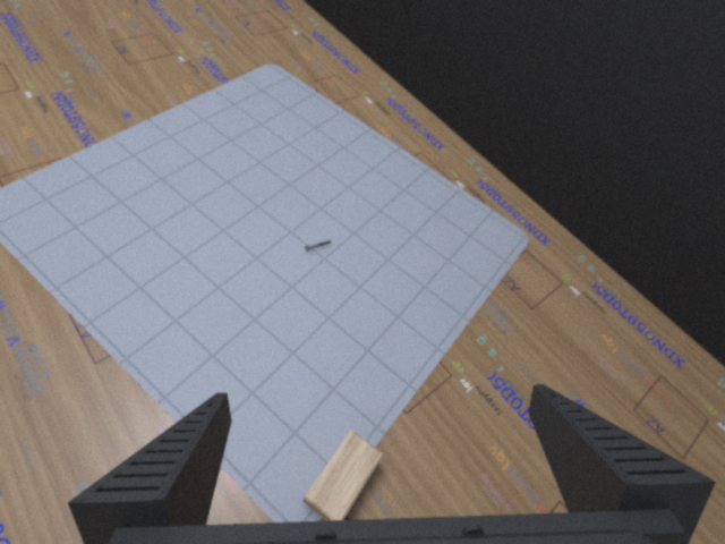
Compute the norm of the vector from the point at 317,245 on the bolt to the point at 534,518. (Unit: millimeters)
~318 millimetres
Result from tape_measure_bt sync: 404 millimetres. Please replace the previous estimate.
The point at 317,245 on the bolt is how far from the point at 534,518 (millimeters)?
404 millimetres
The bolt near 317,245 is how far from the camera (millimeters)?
~506 millimetres
